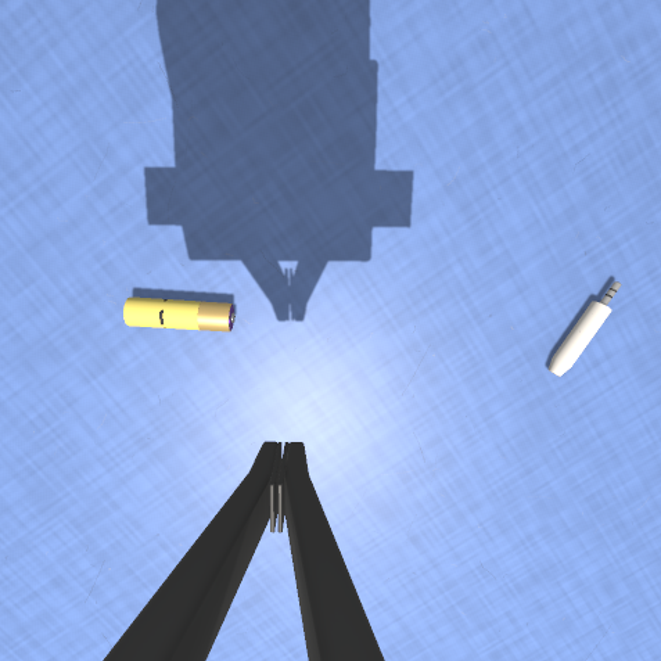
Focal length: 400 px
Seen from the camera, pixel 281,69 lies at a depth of 19cm.
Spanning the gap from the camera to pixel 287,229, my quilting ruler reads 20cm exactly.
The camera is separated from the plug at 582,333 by 21cm.
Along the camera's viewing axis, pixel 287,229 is 20cm out.
